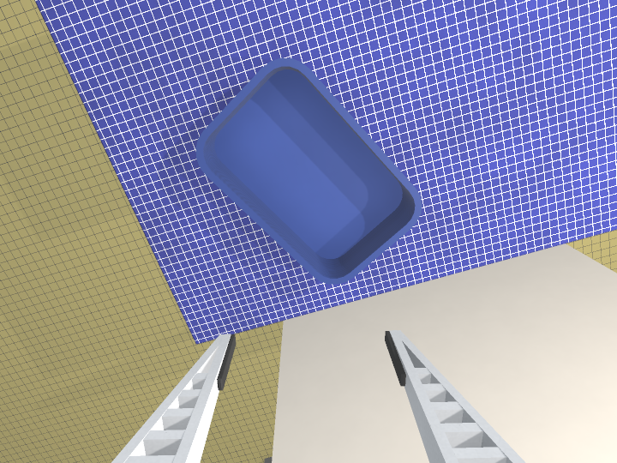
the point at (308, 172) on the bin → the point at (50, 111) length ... 116.6 cm
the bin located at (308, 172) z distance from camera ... 45.8 cm
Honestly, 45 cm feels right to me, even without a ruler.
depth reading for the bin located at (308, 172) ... 45.8 cm
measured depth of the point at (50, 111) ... 124.2 cm
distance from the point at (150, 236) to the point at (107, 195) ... 98.5 cm
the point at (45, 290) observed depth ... 144.7 cm
